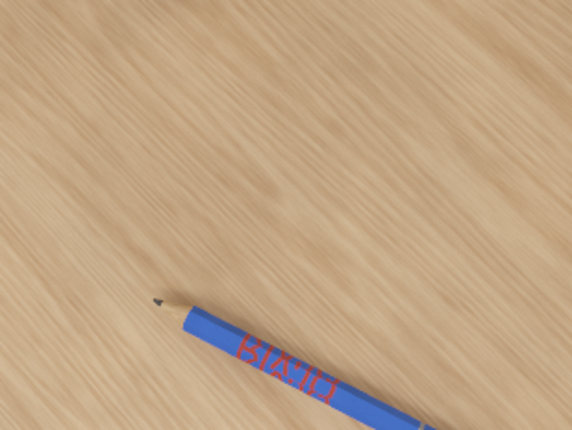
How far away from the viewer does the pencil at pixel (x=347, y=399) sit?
approximately 41 cm
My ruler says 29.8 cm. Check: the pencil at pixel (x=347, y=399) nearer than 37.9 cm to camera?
yes
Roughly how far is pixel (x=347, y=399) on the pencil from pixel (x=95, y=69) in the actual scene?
approximately 11.6 cm
